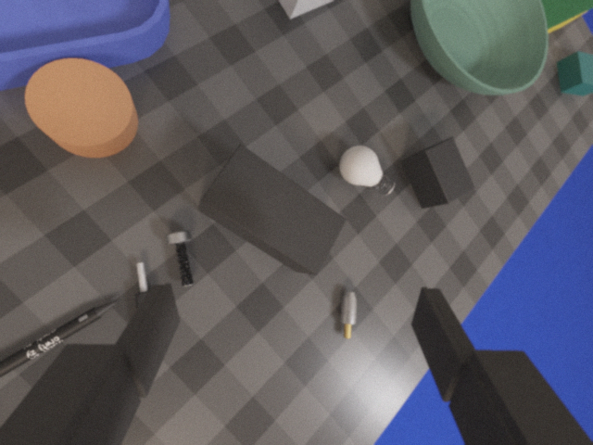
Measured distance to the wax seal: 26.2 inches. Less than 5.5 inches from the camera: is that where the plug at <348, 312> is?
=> no
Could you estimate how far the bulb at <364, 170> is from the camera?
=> 8.5 inches
